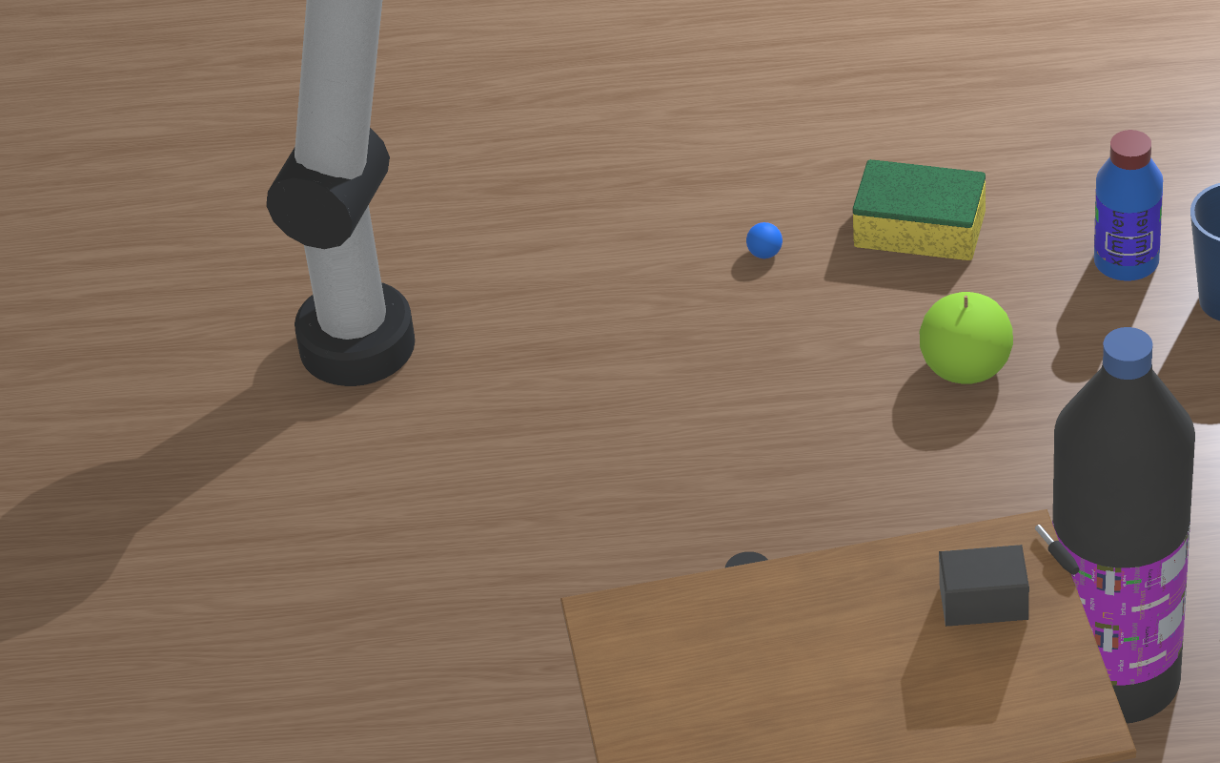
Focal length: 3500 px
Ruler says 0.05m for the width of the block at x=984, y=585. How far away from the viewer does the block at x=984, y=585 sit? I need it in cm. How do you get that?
Real size = 5.0 cm (your figure)
Endpoints: (940, 589), (1027, 581)
Apparent size = sqrt((1027 - 940)^2 + (589 - 581)^2) = 87 px
Depth = focal length * real size / apparent size = 3500 * 5.0 / 87 = 201.1 cm
